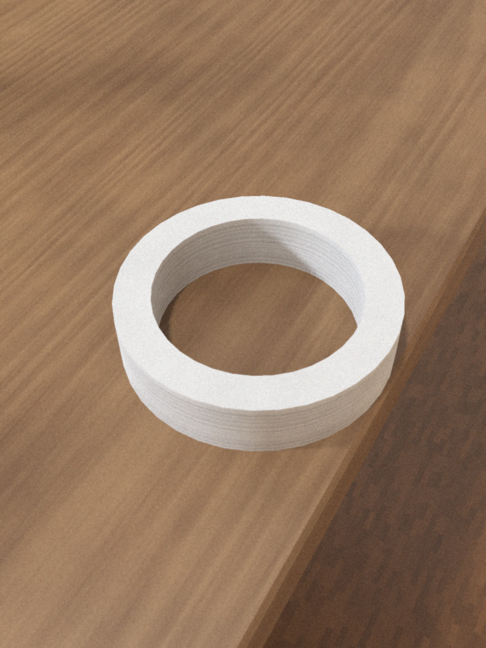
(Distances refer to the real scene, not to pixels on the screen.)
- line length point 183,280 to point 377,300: 8 cm
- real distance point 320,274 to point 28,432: 13 cm
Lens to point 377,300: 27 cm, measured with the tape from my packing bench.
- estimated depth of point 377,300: 27 cm
